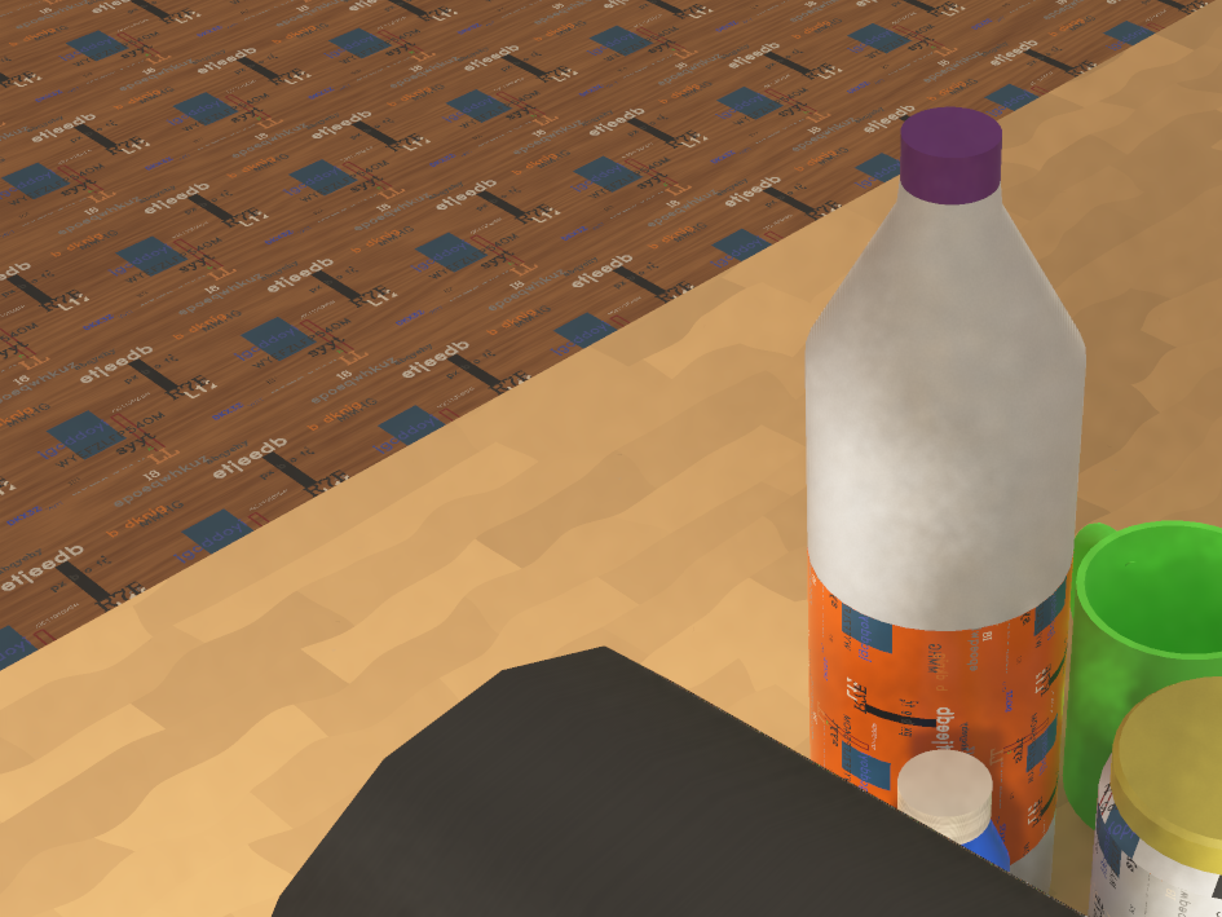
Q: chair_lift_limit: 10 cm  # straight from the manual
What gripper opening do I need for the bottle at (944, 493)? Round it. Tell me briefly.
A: Close to 8 cm.
